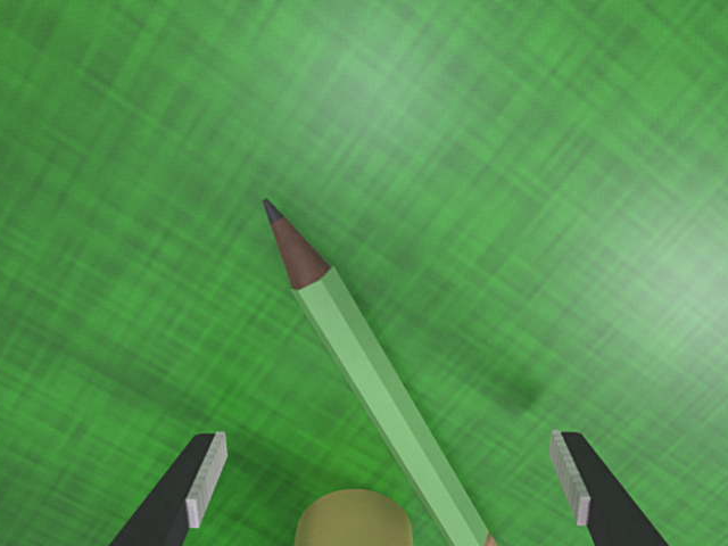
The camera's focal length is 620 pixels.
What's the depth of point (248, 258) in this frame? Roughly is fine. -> That's 0.14 metres.
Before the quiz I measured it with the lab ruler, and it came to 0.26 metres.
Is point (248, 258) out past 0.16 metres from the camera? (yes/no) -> Yes
